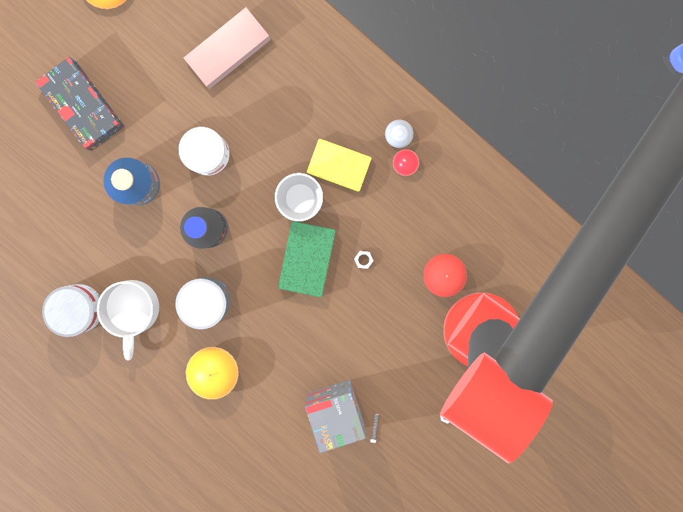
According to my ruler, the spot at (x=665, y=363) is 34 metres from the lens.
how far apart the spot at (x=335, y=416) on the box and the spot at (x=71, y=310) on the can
~0.42 metres.
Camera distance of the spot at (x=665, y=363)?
34 metres can't be right. It looks like about 2.38 metres.
